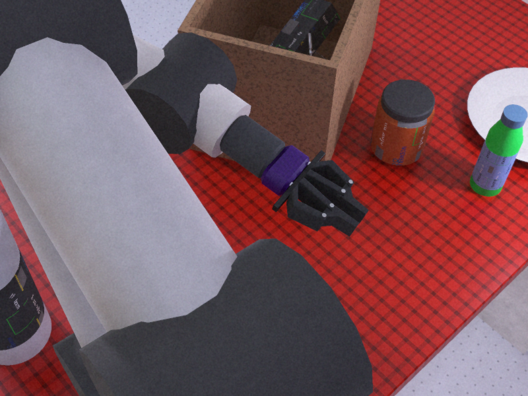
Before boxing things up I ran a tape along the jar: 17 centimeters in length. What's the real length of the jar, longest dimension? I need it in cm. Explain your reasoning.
True span ≈ 17.0 cm (given)
Answer: 17.0 cm
